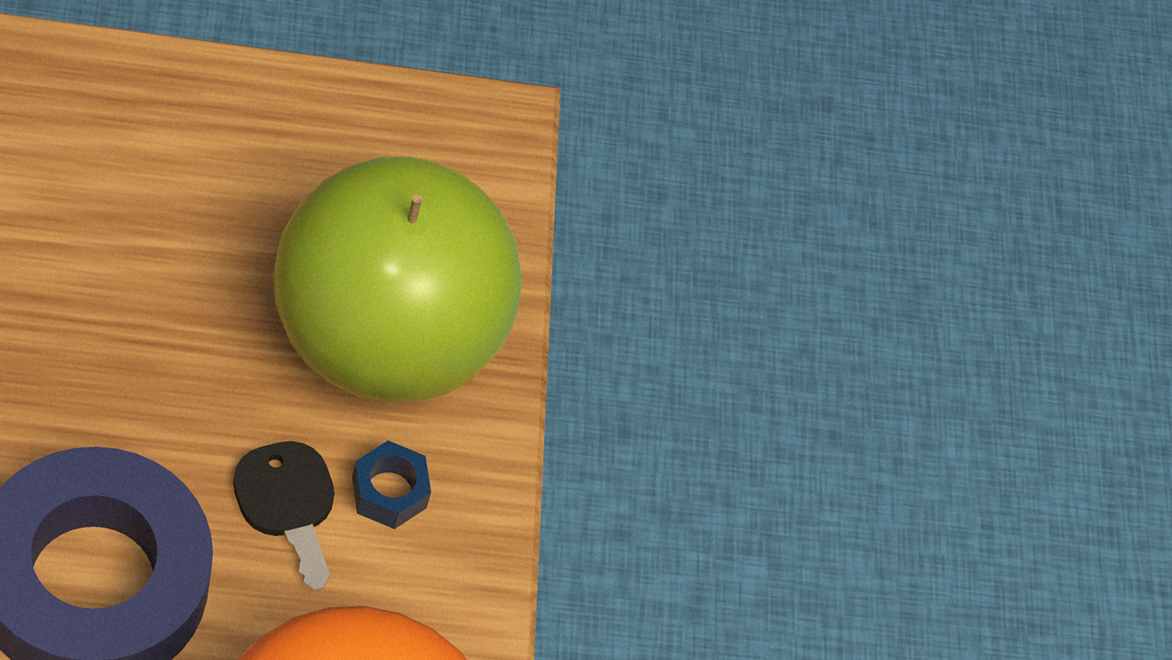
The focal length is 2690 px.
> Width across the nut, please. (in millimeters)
Approx. 22 millimetres.
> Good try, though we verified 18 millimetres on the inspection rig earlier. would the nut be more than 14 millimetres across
Yes.
